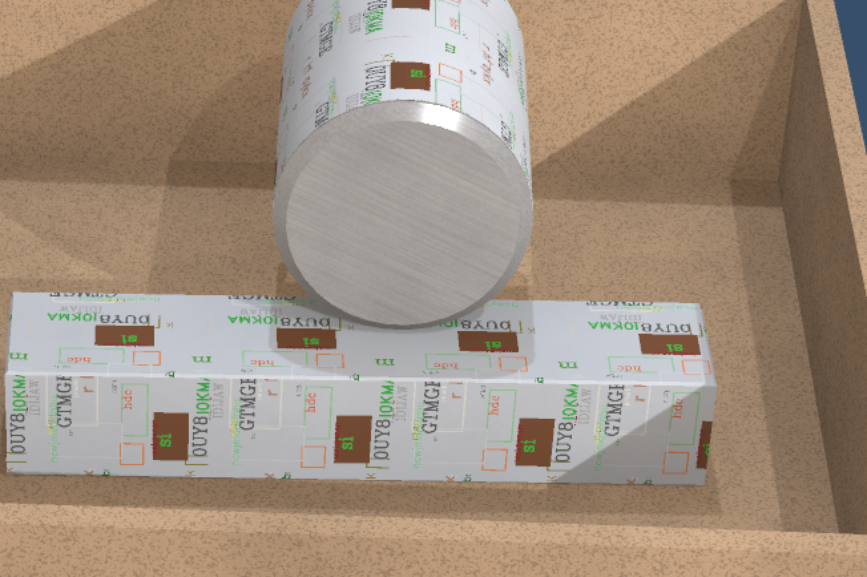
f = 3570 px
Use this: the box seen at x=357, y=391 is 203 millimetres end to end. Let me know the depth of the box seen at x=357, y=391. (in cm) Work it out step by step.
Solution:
Actual size = 20.3 cm (your figure)
Opposite edges: (5, 383), (715, 394)
Apparent size = √((715 - 5)² + (394 - 383)²) = 710 px
Depth = focal length · actual size / apparent size = 3570 · 20.3 / 710 = 102.1 cm
